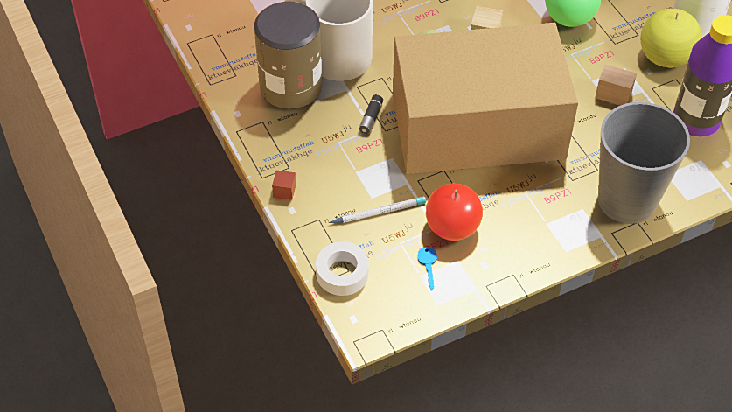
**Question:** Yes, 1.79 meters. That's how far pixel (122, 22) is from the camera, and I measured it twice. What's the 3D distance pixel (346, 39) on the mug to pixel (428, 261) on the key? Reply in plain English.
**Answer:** Straight-line distance, pixel (346, 39) on the mug to pixel (428, 261) on the key: 0.21 meters.

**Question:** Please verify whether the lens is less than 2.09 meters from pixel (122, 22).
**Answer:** Yes

